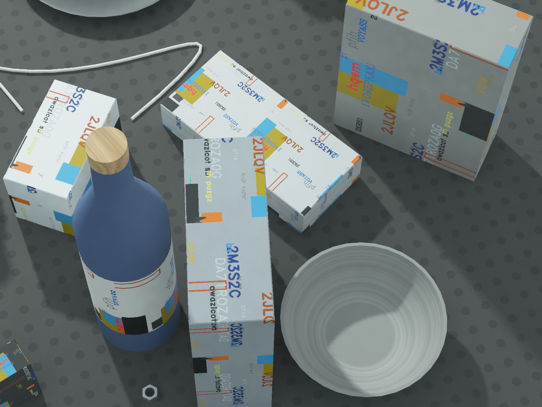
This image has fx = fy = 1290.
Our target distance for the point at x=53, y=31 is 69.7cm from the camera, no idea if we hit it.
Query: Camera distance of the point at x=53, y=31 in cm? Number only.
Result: 133.1
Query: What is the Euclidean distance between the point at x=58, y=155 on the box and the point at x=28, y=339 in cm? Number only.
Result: 16.8
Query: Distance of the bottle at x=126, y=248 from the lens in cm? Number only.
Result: 99.4
